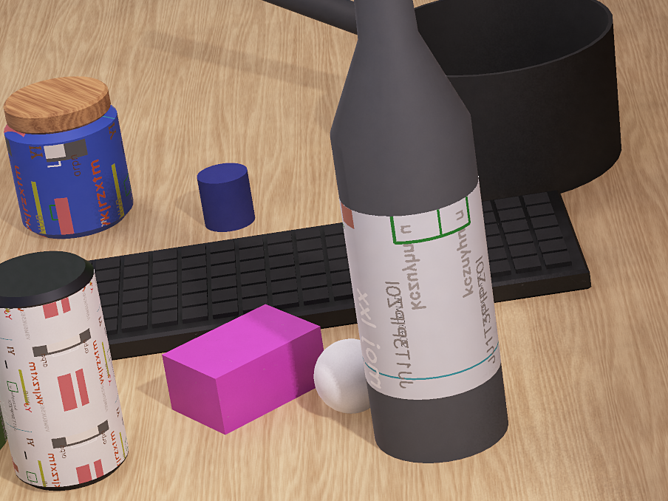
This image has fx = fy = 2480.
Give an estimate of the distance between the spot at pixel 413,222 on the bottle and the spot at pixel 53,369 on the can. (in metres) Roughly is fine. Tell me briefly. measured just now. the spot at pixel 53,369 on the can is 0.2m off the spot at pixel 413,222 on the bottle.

Based on your figure, 0.2m.

